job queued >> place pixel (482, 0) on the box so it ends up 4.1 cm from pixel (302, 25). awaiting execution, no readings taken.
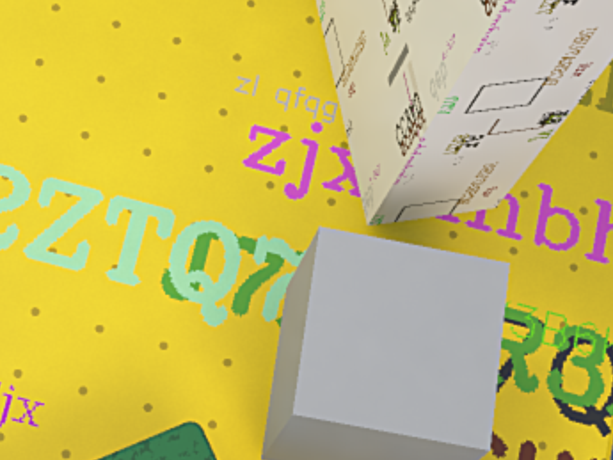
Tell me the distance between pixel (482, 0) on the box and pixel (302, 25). about 13.8 cm
